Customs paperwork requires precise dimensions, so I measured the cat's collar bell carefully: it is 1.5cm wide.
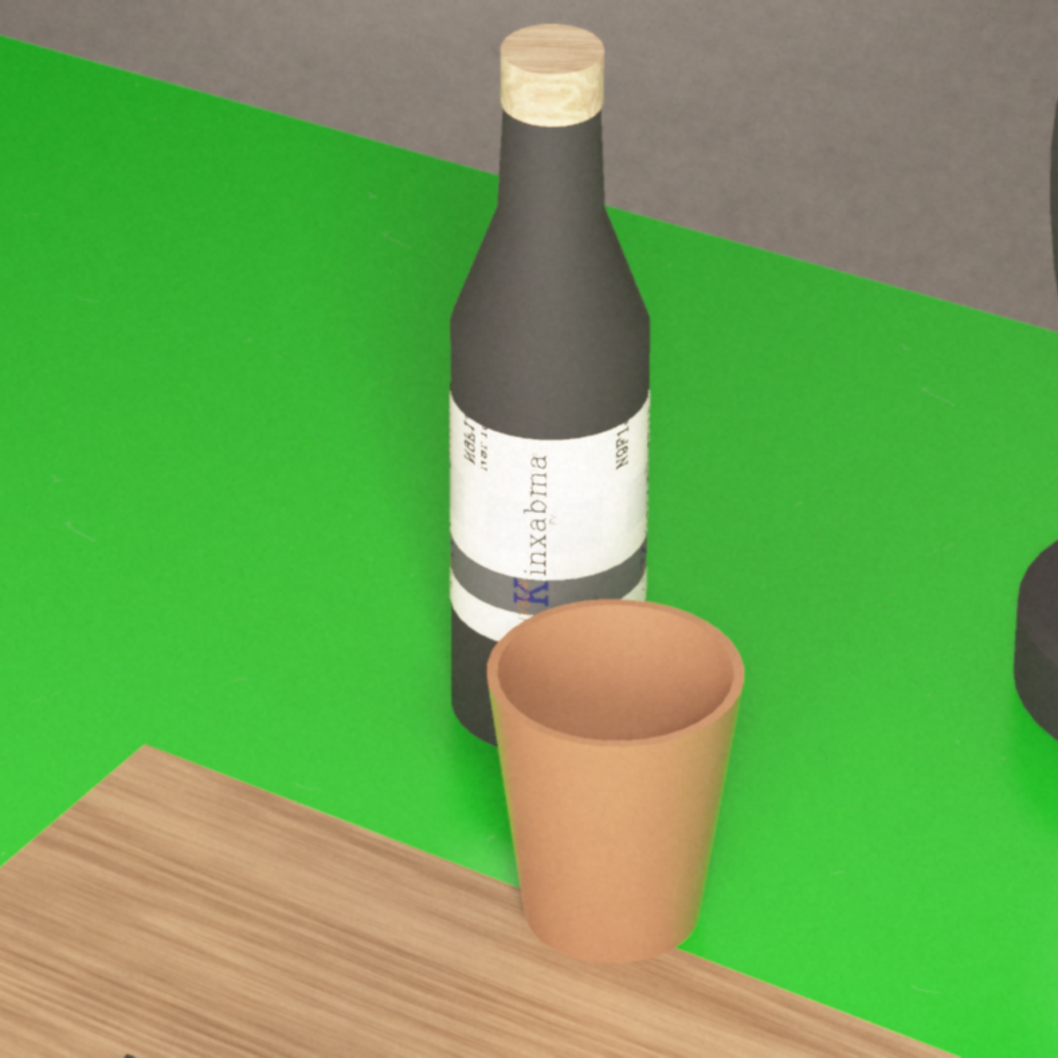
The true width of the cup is 6cm.
